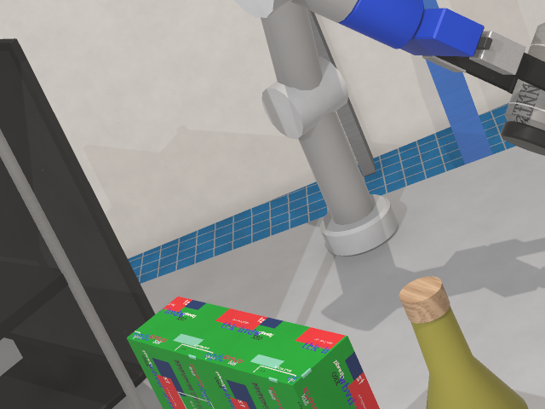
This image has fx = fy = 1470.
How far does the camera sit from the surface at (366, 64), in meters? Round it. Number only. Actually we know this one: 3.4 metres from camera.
3.4
